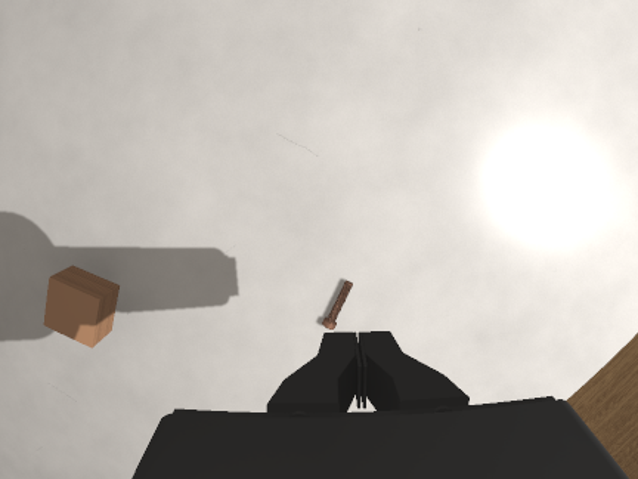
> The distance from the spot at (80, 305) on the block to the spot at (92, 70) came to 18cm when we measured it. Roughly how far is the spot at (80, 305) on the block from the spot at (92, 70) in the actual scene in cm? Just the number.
18
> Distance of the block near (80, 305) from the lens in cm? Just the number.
32
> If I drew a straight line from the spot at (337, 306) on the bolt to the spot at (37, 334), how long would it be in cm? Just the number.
27
